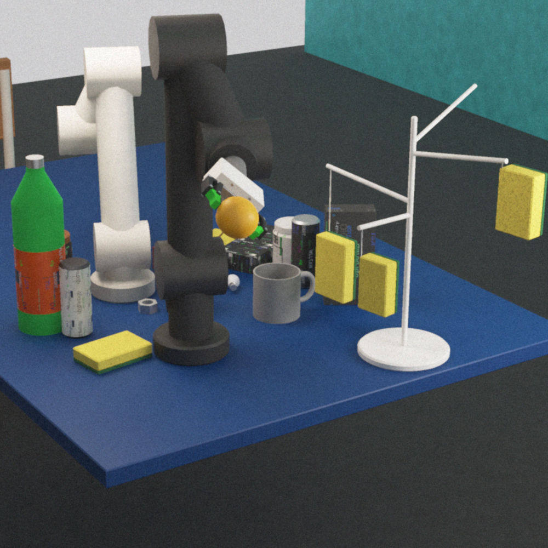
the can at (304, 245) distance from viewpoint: 268 centimetres
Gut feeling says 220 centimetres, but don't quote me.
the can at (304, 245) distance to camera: 268 centimetres
